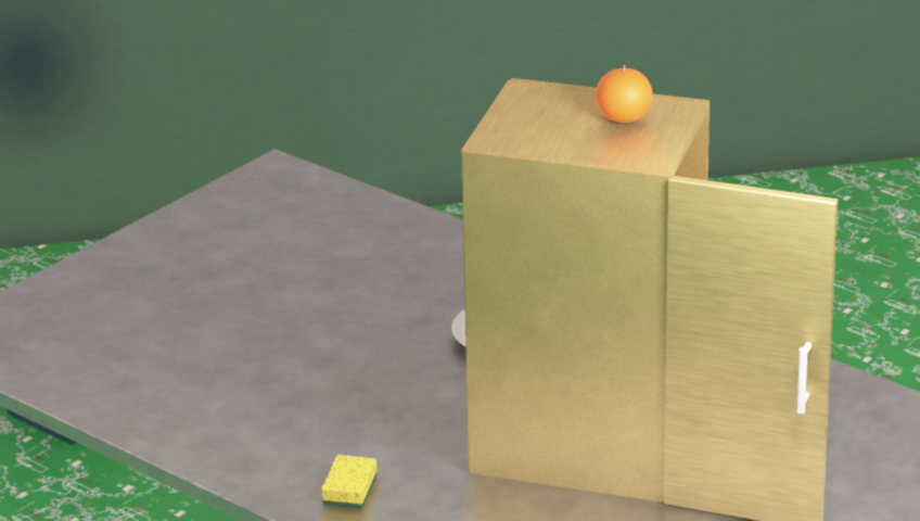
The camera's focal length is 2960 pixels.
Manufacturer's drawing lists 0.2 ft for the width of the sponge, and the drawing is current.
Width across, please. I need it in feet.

0.2 ft

